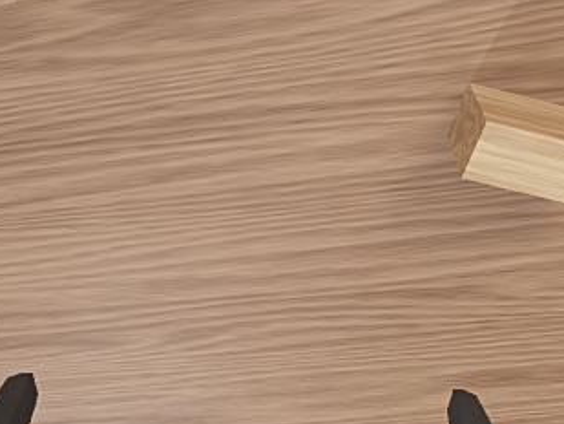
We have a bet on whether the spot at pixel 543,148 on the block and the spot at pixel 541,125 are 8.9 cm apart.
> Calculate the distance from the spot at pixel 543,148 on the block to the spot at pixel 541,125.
0.8 cm
